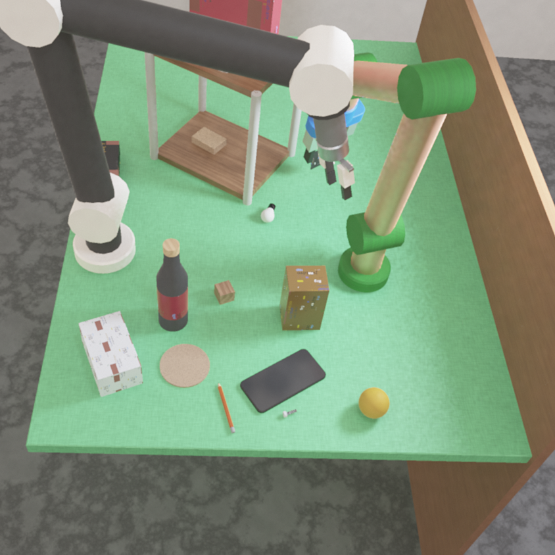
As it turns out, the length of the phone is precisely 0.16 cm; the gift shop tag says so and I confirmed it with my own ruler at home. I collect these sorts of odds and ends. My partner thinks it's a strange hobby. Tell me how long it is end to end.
About 0.16 meters, going by the photo. Is 0.16 cm a typo?
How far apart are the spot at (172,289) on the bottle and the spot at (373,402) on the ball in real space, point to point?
approximately 0.42 meters
